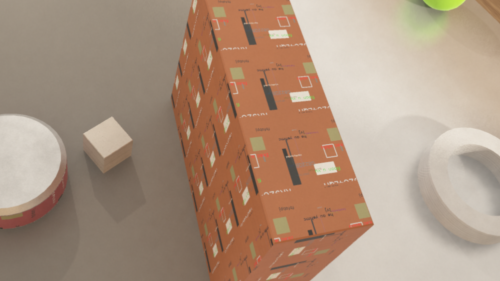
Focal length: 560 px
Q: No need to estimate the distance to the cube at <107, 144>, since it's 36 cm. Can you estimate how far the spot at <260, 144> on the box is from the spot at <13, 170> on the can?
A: 16.3 cm.
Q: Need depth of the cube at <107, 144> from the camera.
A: 36 cm.
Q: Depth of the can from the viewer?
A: 32.9 cm.
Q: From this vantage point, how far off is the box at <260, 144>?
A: 26.2 cm.
